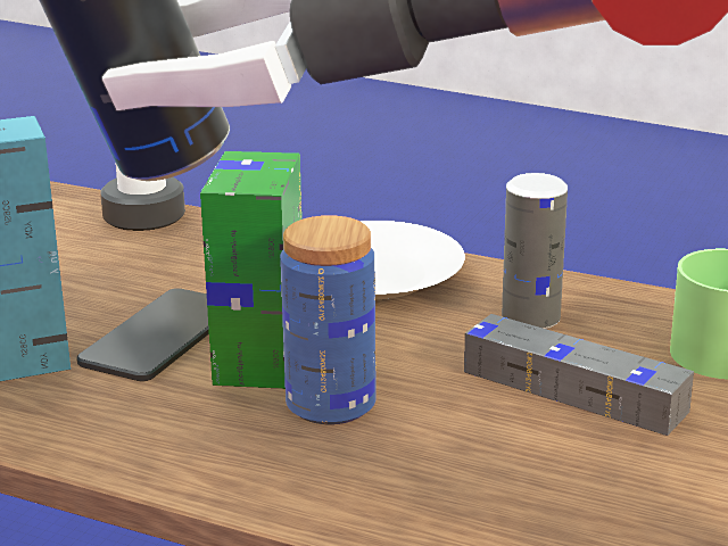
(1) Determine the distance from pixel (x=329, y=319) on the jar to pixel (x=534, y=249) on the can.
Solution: 9.3 inches
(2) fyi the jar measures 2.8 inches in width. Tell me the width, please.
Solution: 2.8 inches
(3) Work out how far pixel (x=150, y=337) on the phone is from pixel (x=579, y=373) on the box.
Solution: 14.9 inches
